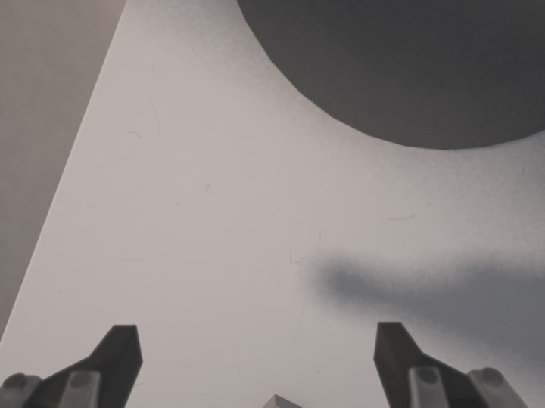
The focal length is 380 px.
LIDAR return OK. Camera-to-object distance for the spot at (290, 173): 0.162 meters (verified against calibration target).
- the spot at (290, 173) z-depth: 0.162 meters
